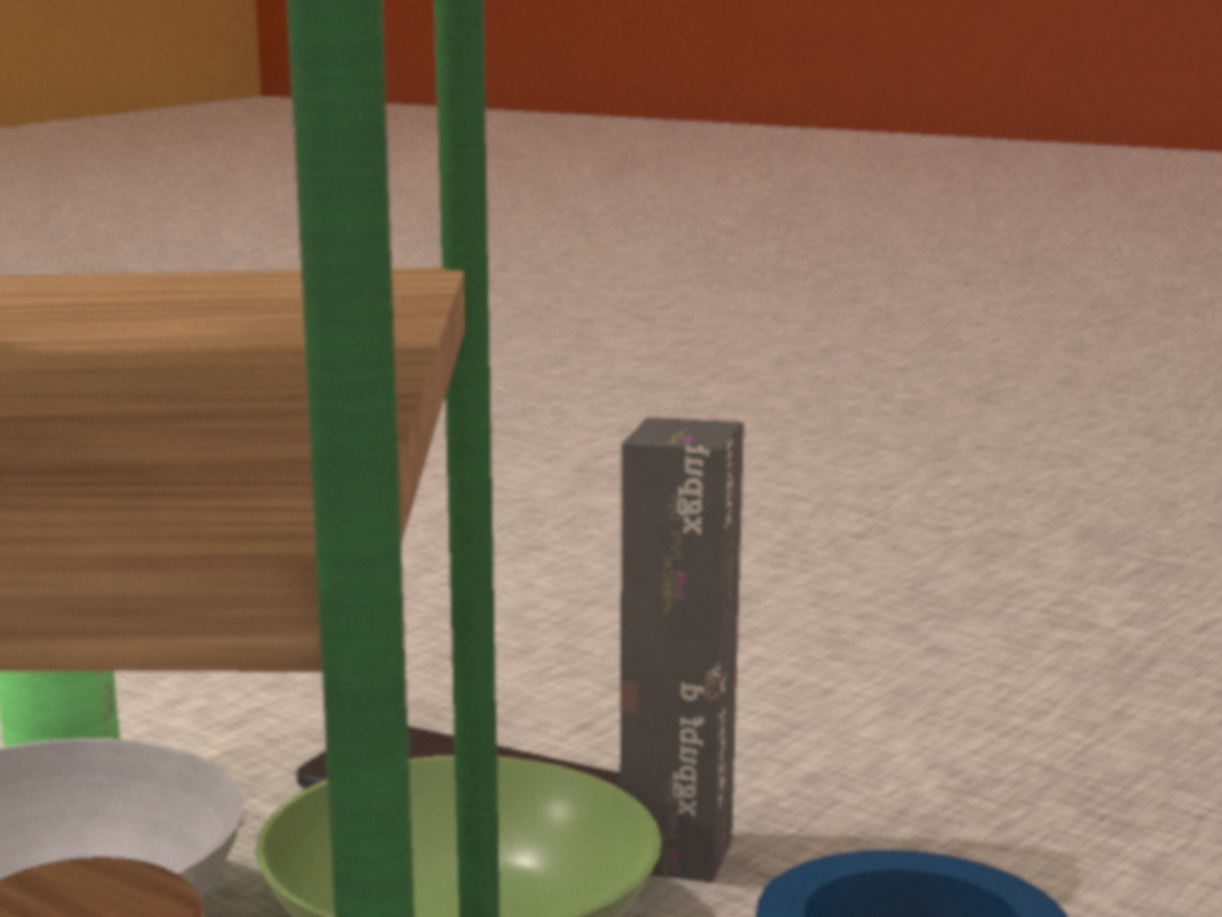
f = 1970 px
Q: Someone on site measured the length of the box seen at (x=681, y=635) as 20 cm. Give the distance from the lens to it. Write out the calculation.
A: True span = 20.0 cm, as given
Edge pixels: (671, 876), (683, 418)
Span in the image = sqrt((683 - 671)^2 + (876 - 418)^2) = 458 px
Distance from the camera = focal length * true span / span in the image = 1970 * 20.0 / 458 = 86.0 cm
